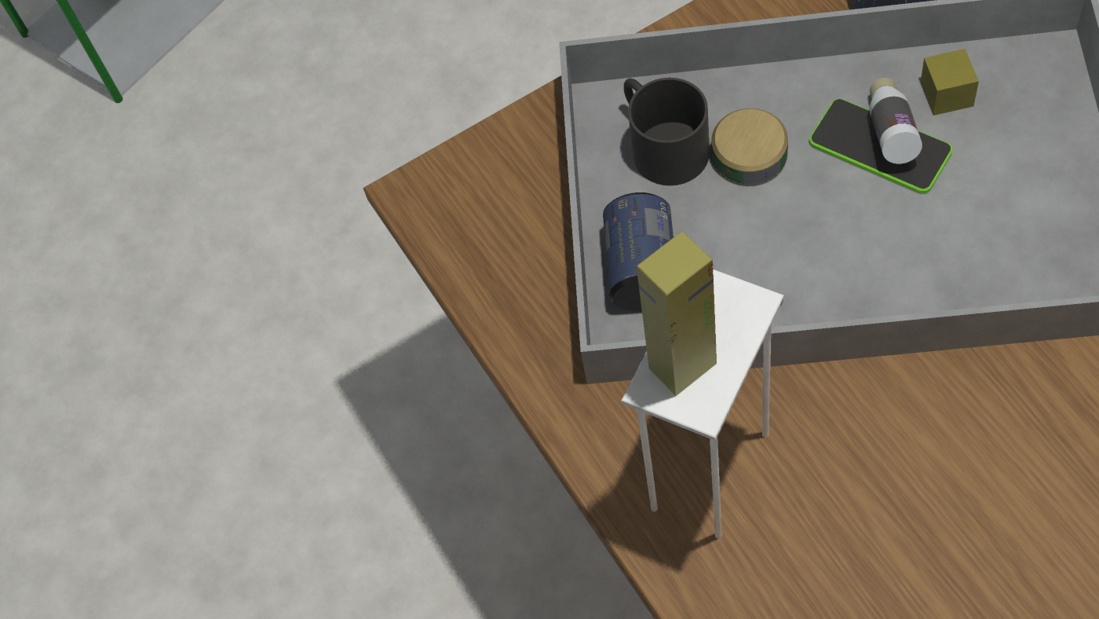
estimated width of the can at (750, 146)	0.08 meters
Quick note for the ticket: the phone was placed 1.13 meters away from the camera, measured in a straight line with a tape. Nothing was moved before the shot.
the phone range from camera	1.13 meters
